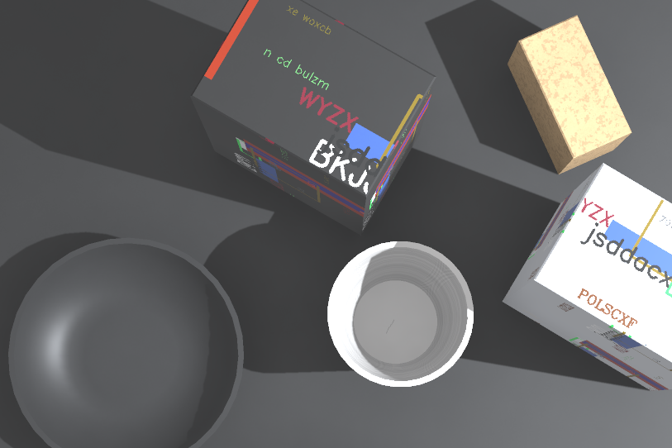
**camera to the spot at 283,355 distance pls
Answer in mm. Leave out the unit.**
962

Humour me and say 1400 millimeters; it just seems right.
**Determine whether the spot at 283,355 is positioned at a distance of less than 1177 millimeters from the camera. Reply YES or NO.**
YES.

